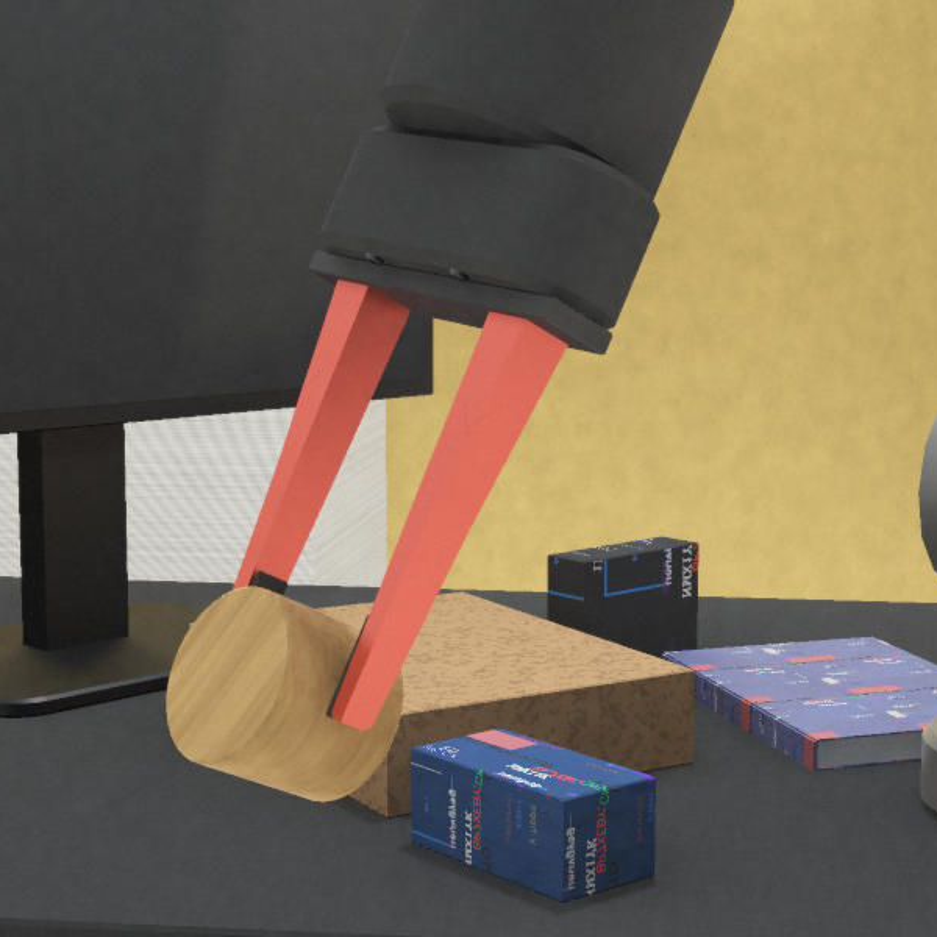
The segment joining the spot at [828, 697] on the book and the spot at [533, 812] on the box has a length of 29.2 cm.
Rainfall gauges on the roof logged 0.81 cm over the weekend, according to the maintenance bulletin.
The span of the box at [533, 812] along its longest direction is 11 cm.
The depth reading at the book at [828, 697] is 105 cm.
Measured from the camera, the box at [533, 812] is 79.6 cm away.
